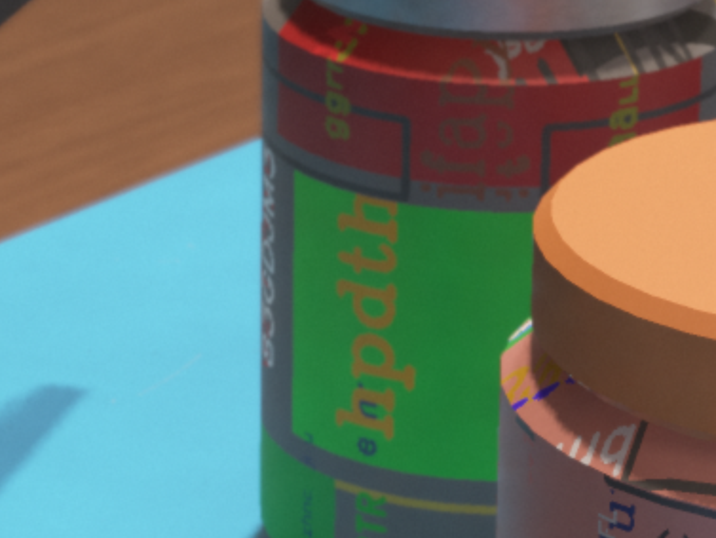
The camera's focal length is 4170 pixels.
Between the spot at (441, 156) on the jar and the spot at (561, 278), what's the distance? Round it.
The 3D distance between the spot at (441, 156) on the jar and the spot at (561, 278) comes to 14 centimetres.

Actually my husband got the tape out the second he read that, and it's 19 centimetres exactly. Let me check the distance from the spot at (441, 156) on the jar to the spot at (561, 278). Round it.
The distance from the spot at (441, 156) on the jar to the spot at (561, 278) is 19 centimetres.

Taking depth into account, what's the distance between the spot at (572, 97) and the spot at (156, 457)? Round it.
Measured in 3D, the distance from the spot at (572, 97) to the spot at (156, 457) is 17 centimetres.

